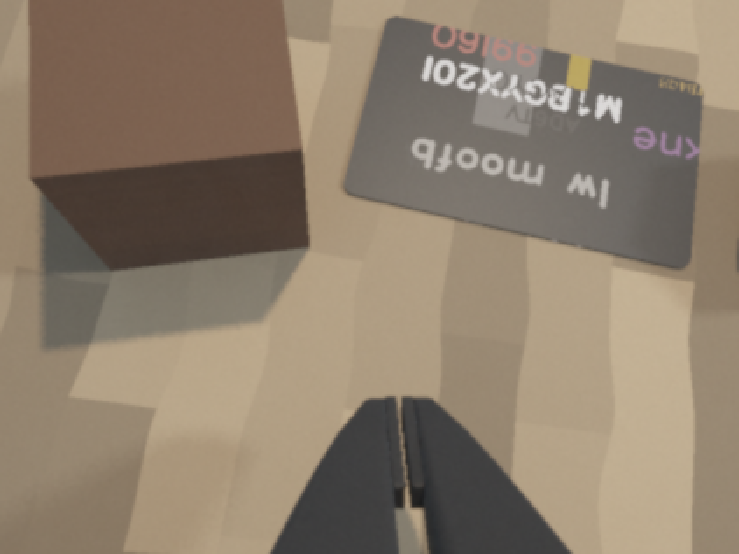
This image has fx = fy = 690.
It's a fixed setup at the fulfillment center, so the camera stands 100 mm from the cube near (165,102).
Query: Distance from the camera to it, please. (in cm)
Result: 10 centimetres
